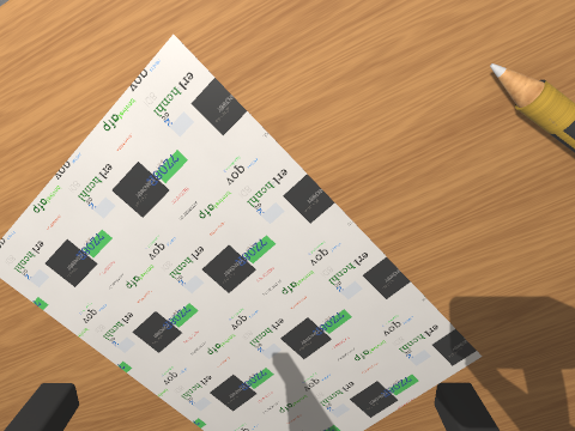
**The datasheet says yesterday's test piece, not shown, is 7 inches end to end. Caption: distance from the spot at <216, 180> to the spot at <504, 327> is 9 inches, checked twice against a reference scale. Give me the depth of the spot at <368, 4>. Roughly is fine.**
8 inches

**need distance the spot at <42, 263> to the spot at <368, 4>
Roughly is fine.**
11 inches

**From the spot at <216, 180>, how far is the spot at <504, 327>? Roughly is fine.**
9 inches

